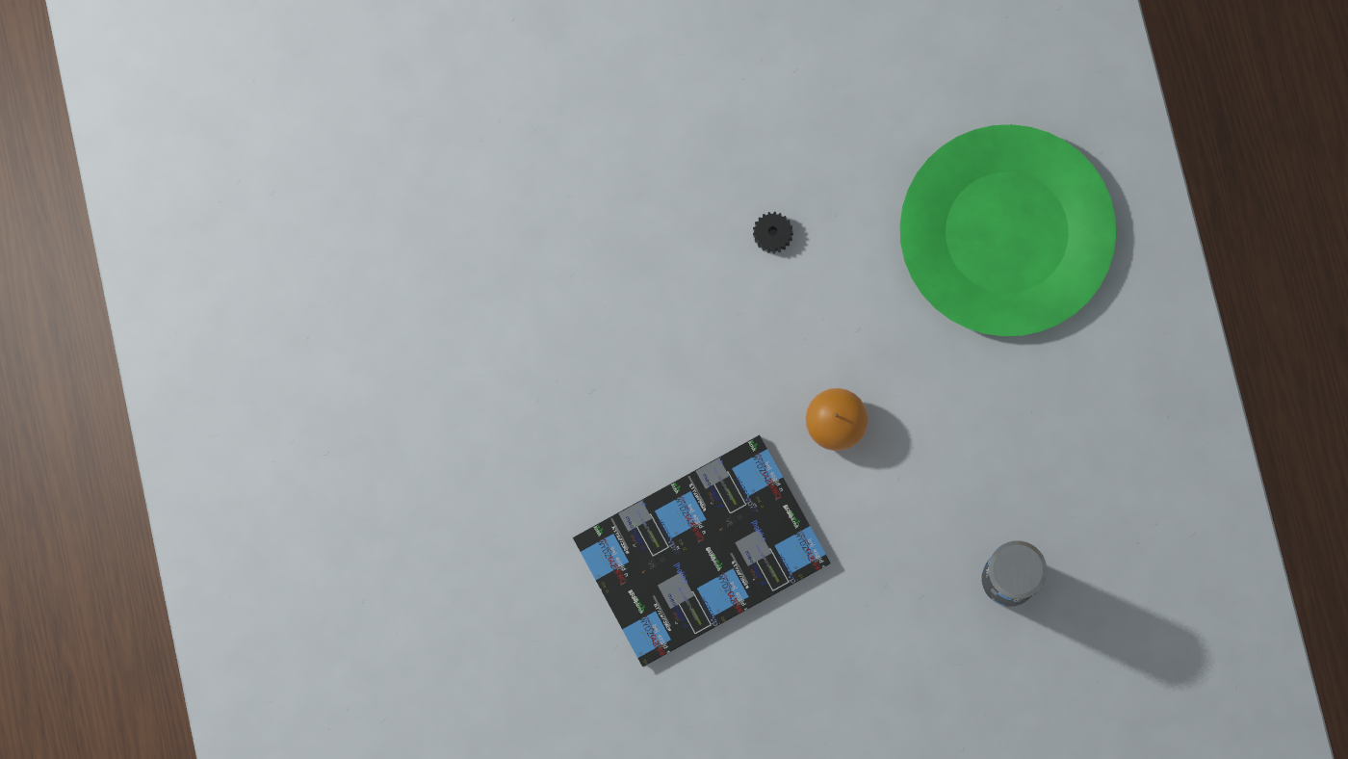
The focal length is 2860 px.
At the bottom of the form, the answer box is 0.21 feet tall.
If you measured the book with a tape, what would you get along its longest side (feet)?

0.7

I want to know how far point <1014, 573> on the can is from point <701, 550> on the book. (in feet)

1

